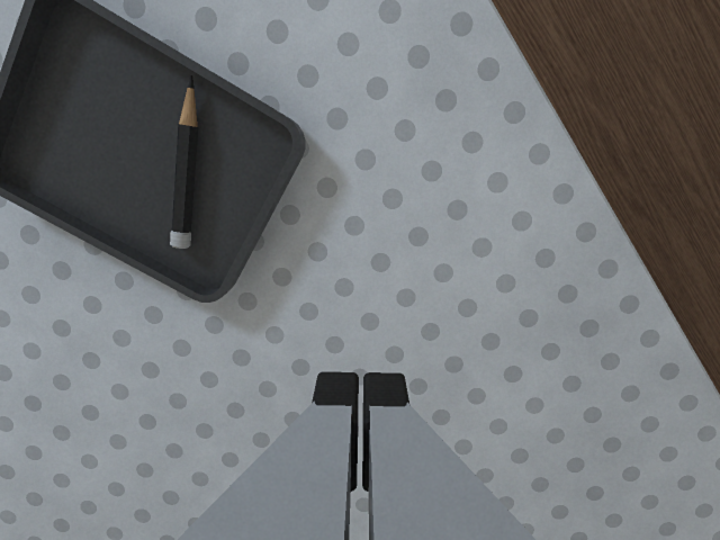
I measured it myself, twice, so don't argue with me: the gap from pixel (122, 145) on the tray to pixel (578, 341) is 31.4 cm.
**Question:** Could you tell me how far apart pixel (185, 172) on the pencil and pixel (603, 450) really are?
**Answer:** 33.5 cm

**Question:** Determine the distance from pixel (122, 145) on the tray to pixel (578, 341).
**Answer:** 31.4 cm

